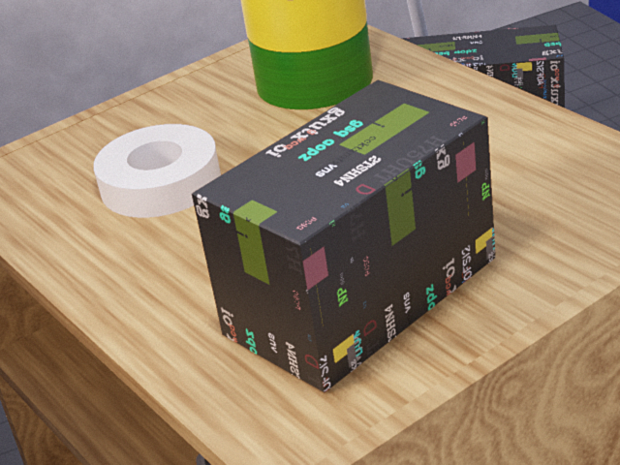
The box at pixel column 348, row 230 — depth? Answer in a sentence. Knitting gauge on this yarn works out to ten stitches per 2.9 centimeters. The box at pixel column 348, row 230 sits about 52 centimeters away.
